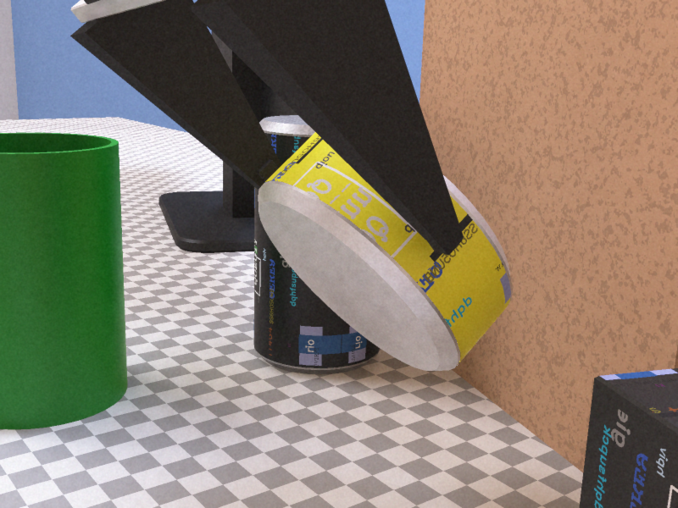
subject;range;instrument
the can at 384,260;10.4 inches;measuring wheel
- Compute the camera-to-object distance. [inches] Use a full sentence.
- Relative to the camera, the can at 384,260 sits at a depth of 10.4 inches.
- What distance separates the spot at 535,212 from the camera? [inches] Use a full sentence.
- Along the camera's viewing axis, the spot at 535,212 is 15.7 inches out.
